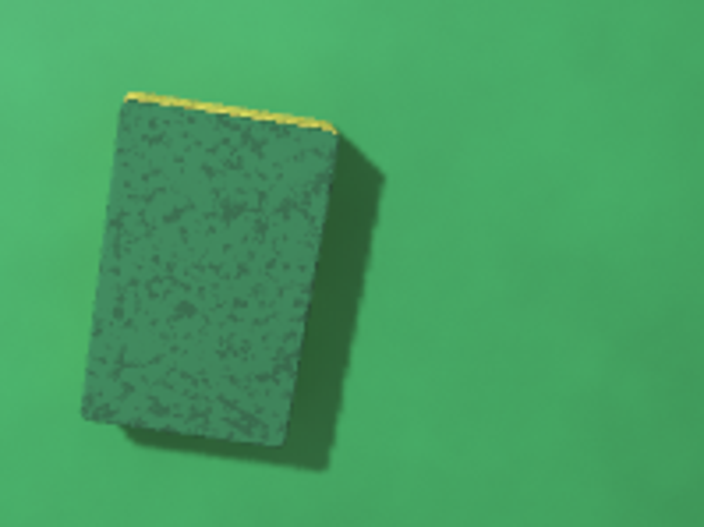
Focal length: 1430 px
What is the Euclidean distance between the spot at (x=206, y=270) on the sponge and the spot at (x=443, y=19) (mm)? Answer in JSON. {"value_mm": 107}
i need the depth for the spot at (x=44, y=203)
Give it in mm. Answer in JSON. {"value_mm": 456}
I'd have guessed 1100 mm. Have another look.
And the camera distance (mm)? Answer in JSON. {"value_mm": 456}
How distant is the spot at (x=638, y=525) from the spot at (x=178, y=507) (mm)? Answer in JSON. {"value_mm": 159}
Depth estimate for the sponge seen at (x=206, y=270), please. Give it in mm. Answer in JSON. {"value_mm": 441}
